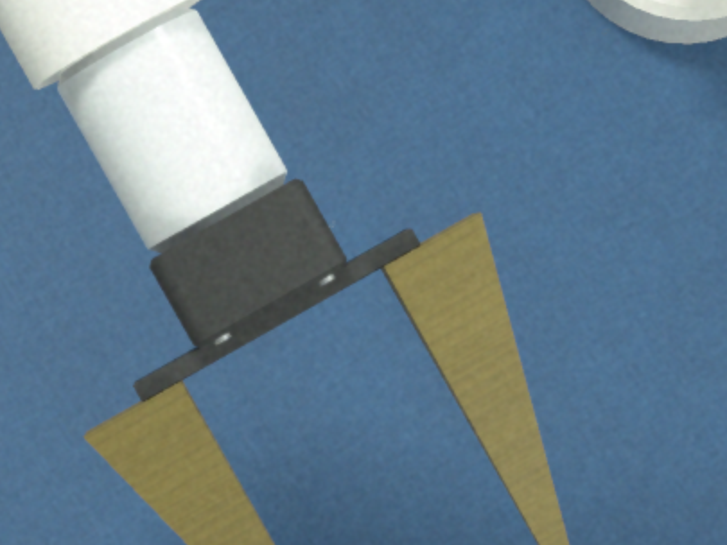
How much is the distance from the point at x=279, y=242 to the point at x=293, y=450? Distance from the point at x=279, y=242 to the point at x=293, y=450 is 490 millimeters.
490 millimeters
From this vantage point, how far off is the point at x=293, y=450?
1701 millimeters
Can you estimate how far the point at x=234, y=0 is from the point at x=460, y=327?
558 millimeters
